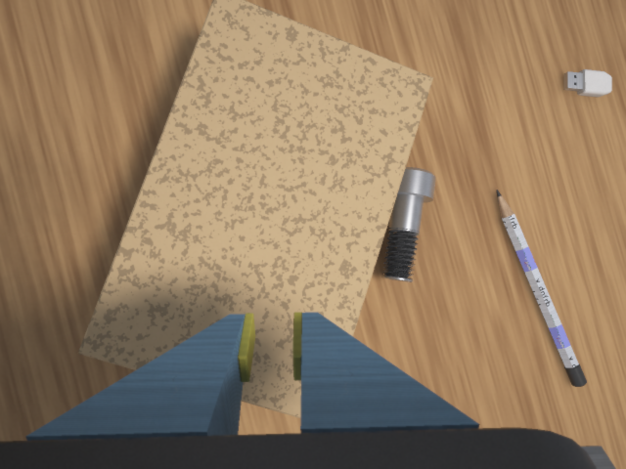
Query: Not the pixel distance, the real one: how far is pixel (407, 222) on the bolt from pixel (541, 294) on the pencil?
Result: About 11.1 cm.
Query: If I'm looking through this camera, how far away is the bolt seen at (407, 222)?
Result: About 28.8 cm.
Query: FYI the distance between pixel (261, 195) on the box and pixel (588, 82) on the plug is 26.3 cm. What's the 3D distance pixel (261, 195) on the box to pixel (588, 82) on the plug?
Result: 26.3 cm.
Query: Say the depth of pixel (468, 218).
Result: About 32.2 cm.
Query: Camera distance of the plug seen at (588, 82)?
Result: About 33.5 cm.
